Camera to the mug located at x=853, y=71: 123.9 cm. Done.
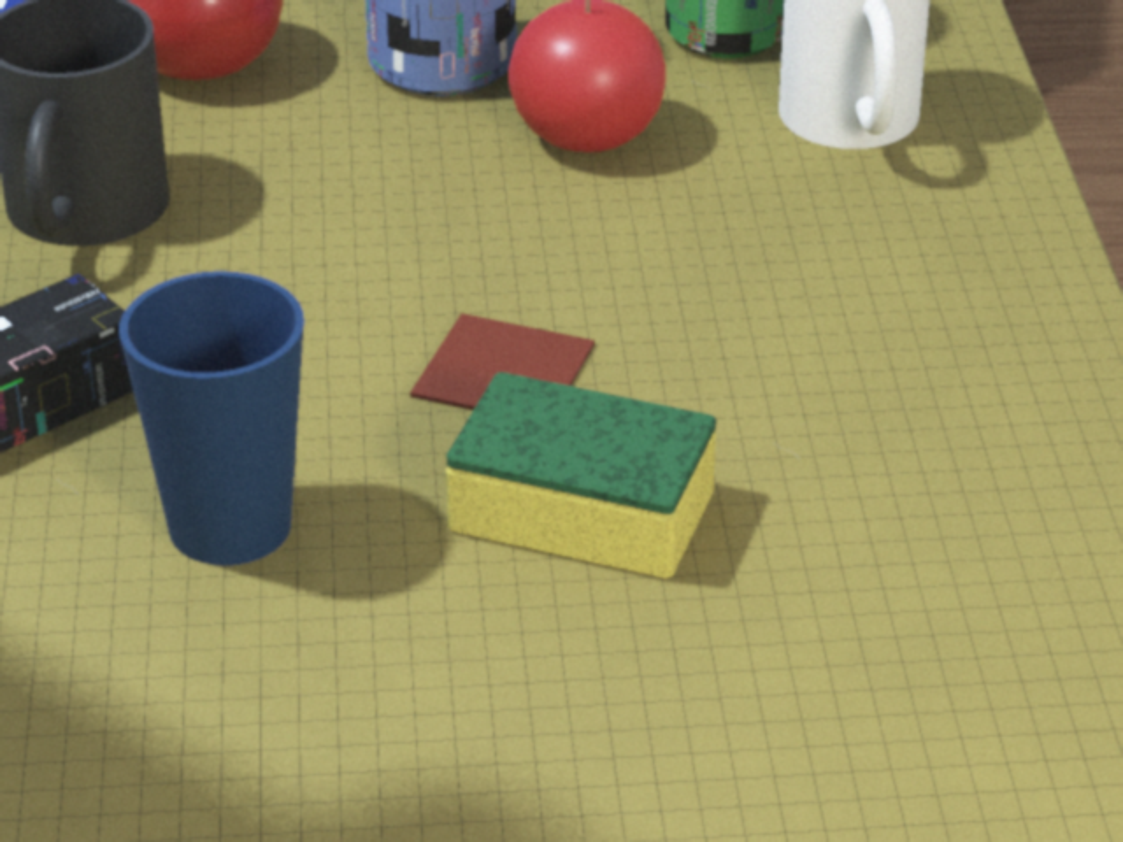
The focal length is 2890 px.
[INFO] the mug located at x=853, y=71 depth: 123.9 cm
